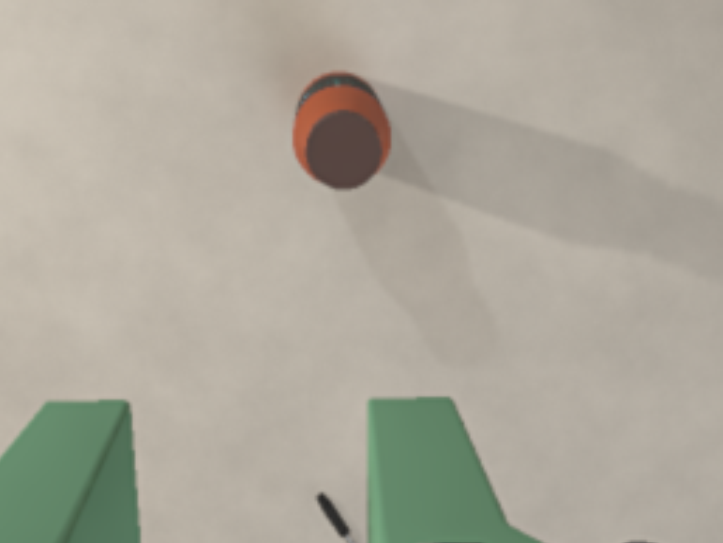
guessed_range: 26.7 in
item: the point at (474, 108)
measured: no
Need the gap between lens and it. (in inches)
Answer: 19.9 in
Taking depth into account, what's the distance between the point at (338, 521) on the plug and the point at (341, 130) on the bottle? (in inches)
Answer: 10.2 in
